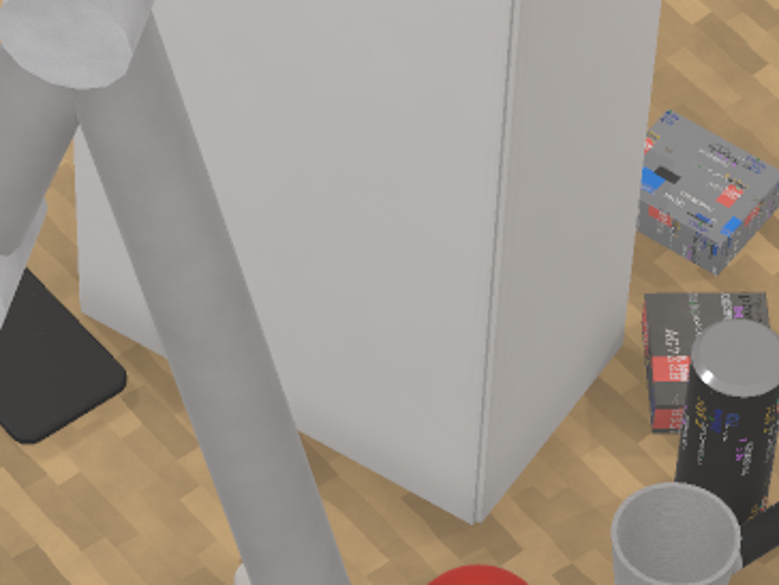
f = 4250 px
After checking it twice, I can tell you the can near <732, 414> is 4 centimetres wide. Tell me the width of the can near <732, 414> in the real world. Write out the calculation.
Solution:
Real size = 4.0 cm (given)
Answer: 4.0 cm
